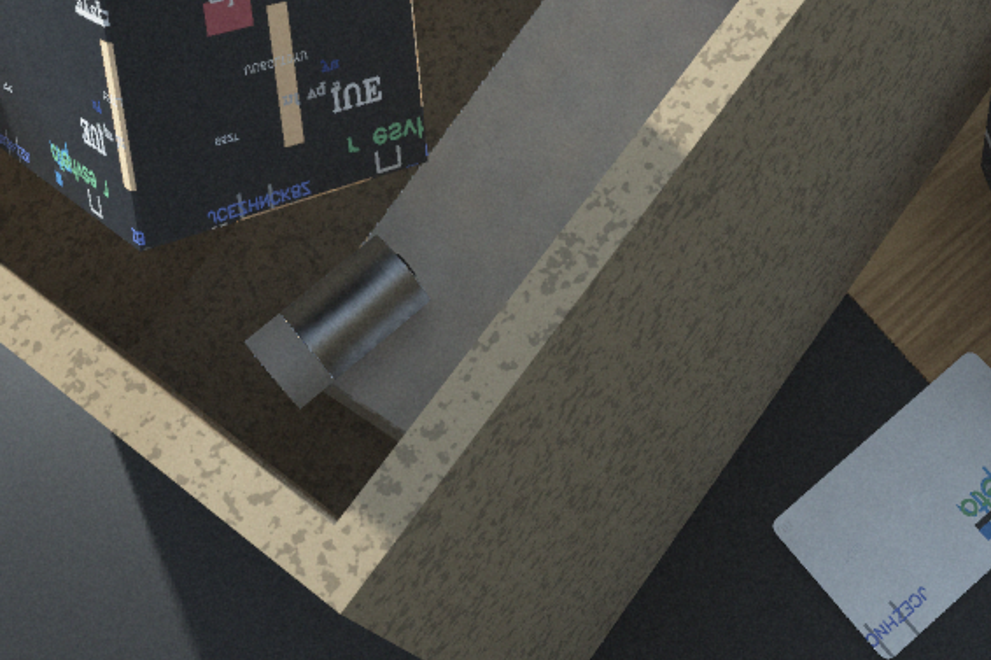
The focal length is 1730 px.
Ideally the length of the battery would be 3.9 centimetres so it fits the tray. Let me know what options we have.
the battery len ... 5 centimetres
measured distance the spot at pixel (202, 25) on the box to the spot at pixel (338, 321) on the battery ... 18.1 centimetres
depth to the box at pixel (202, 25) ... 34.6 centimetres
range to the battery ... 50.7 centimetres
